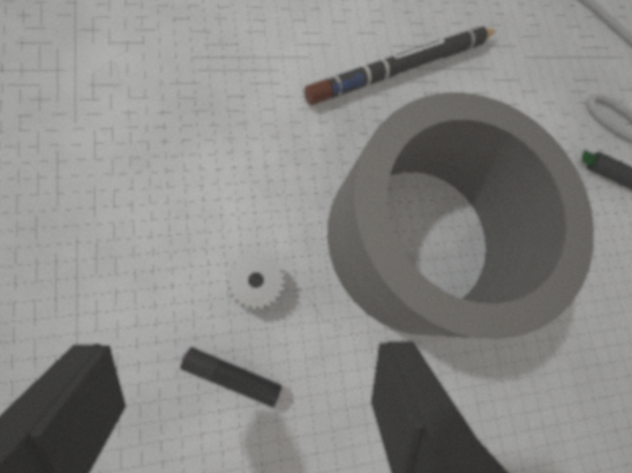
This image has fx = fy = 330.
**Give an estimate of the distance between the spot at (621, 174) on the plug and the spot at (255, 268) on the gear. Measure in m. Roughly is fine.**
0.22 m.

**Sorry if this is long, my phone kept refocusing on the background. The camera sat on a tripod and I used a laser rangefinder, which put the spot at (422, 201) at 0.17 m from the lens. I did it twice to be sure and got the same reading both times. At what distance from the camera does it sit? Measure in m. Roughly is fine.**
0.17 m.

